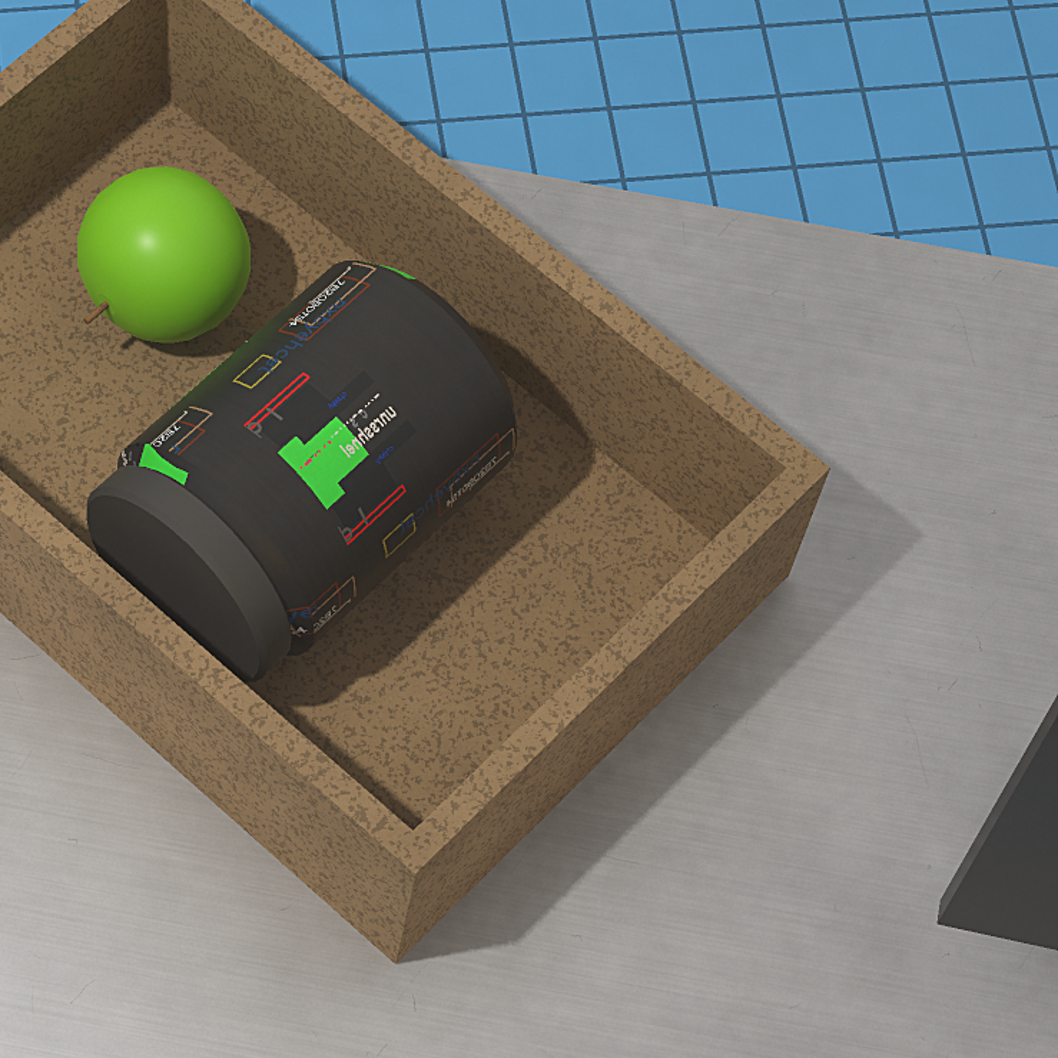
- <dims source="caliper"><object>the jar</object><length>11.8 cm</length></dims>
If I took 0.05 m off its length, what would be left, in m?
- 0.068 m
